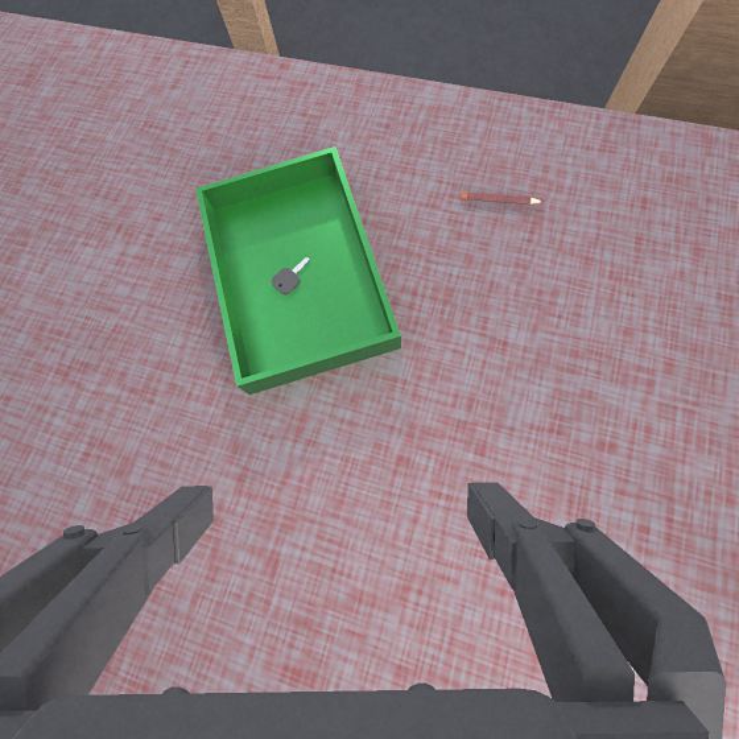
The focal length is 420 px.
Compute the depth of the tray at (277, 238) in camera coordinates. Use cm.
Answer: ~46cm
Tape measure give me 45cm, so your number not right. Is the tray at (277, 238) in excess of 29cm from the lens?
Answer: yes
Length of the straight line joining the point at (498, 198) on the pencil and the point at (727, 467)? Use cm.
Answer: ~32cm
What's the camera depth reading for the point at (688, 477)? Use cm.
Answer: ~36cm
